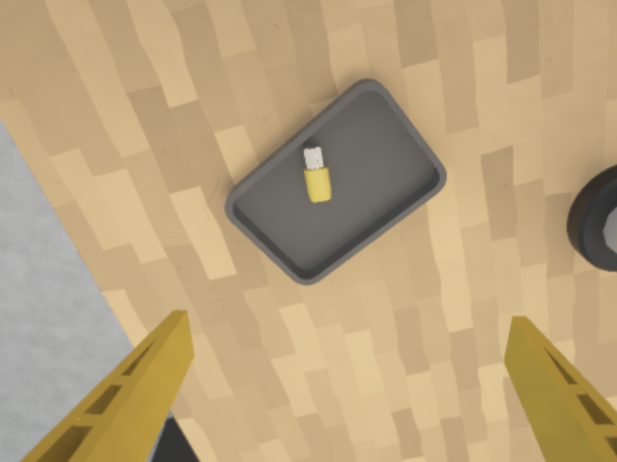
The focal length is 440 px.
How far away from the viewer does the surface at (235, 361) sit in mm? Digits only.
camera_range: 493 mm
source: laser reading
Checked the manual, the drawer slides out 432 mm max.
493

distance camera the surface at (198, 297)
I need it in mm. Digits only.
457

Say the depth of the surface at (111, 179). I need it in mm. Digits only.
404

